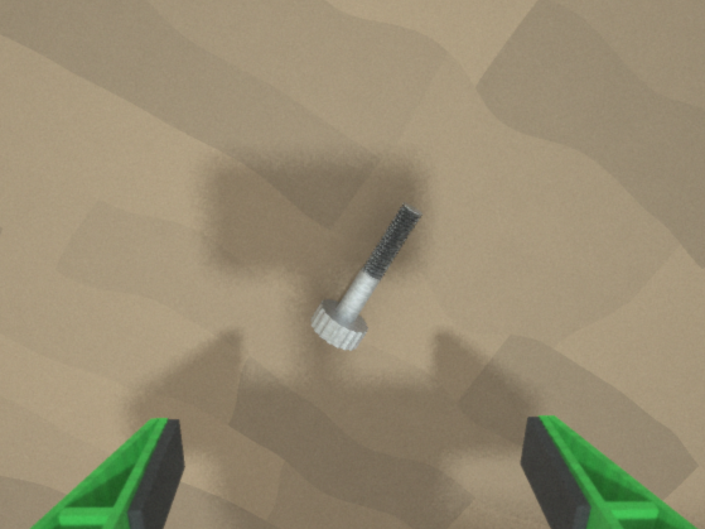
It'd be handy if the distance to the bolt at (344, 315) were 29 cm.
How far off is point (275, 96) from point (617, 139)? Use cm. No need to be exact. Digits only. 11
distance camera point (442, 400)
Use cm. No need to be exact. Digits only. 21
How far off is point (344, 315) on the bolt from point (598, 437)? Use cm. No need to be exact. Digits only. 12
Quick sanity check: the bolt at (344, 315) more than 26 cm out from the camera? No.
